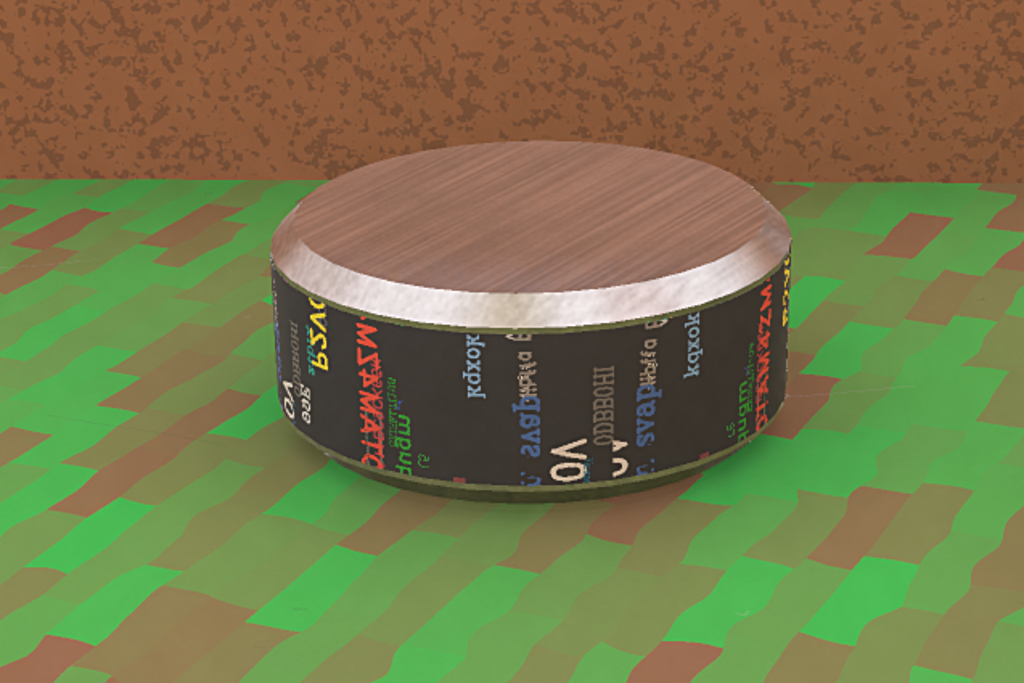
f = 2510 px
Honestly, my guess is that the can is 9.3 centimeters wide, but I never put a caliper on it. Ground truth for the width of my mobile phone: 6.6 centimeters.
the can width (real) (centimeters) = 8.2
